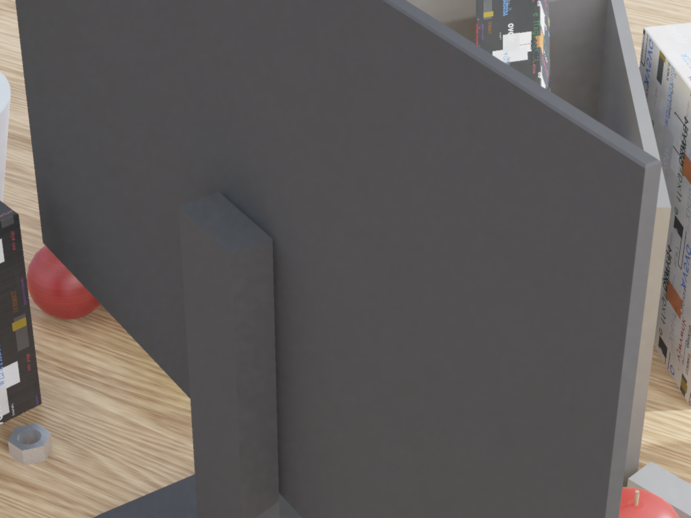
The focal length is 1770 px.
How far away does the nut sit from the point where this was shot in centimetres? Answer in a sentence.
Its depth is about 119.9 cm.

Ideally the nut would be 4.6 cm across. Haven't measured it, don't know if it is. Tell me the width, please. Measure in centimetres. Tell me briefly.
roughly 2.9 cm

